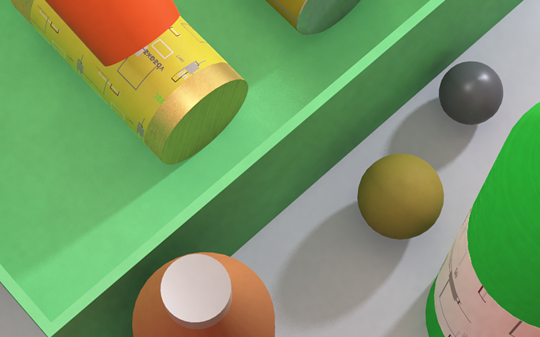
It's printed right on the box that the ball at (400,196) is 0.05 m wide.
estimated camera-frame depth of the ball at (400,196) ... 0.655 m
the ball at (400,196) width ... 0.05 m
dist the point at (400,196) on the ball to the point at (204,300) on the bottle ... 0.206 m
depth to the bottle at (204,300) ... 0.481 m
